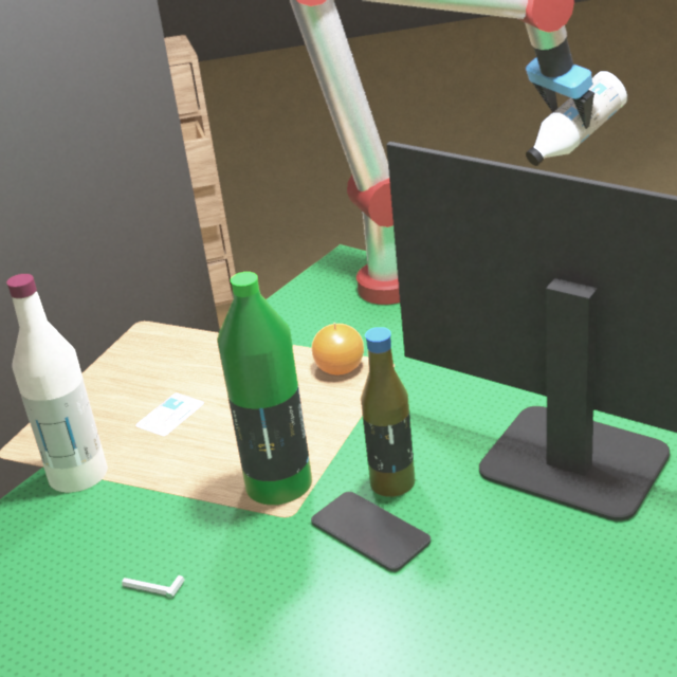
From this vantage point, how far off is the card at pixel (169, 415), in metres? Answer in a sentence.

Seen from the camera, the card at pixel (169, 415) lies at a depth of 1.6 m.

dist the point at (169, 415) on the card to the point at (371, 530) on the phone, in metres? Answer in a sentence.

In the real scene, the point at (169, 415) on the card and the point at (371, 530) on the phone are separated by 0.4 m, point to point.

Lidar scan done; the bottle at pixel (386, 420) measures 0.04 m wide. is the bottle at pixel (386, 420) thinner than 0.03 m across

No.

